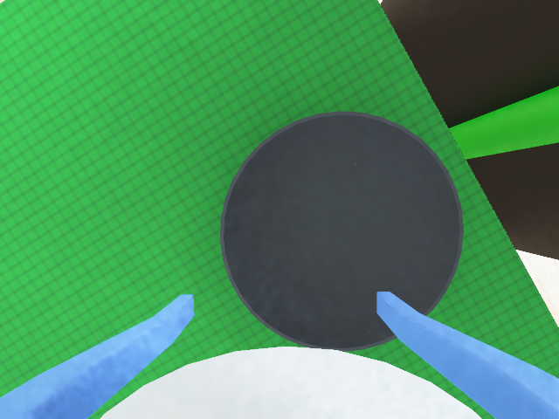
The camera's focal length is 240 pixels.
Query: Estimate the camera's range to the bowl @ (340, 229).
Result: 25.1 centimeters
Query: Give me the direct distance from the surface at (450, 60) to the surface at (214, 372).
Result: 82.3 centimeters
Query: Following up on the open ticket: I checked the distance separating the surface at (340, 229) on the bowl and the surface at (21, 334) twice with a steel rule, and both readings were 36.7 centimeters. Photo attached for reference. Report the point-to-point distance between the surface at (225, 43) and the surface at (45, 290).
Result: 32.4 centimeters
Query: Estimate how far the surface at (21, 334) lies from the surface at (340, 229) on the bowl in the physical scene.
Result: 36.7 centimeters
